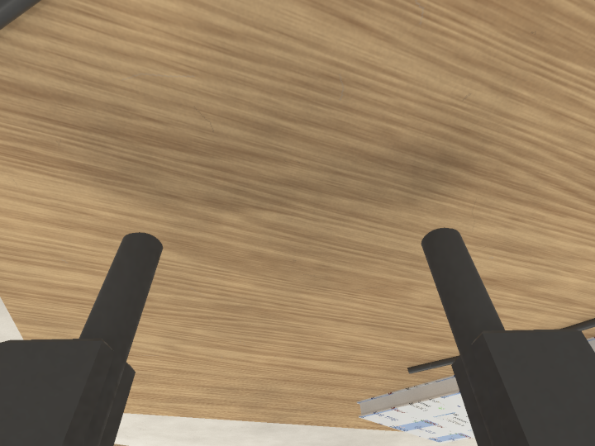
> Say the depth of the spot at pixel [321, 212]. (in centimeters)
11.4
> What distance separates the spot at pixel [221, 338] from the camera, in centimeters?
18.1
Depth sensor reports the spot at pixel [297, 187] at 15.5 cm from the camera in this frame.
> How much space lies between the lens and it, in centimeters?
15.5
